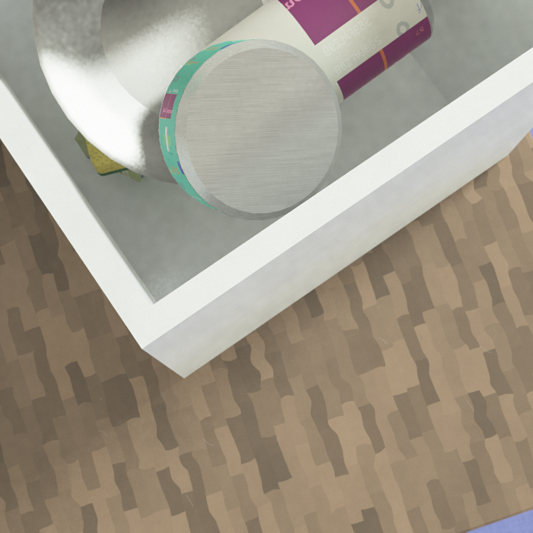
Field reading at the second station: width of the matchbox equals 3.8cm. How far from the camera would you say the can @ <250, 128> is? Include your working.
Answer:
Physical size ≈ 8.8 cm
Endpoints: (159, 129), (341, 129)
Size in the image = 341 - 159 = 182 px
Focal length ≈ 950 px
Distance = focal length · physical size / size in the image = 950 · 8.8 / 182 = 45.9 cm
